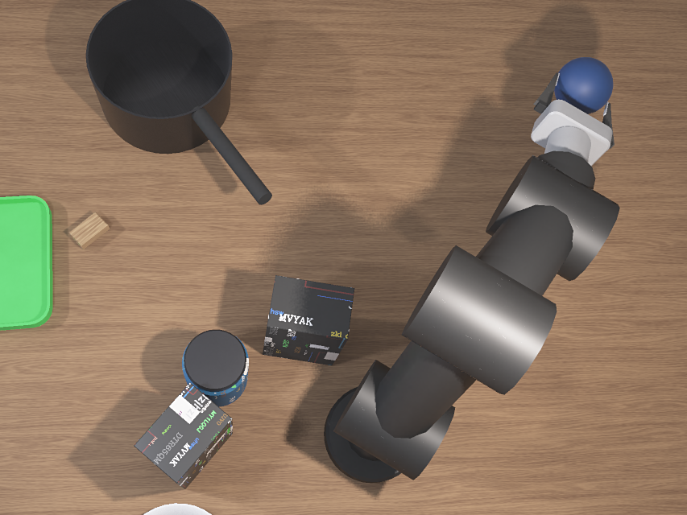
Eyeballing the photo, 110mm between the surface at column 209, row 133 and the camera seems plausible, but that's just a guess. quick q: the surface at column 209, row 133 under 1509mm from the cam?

yes

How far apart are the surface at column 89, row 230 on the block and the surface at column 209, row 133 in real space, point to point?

221mm

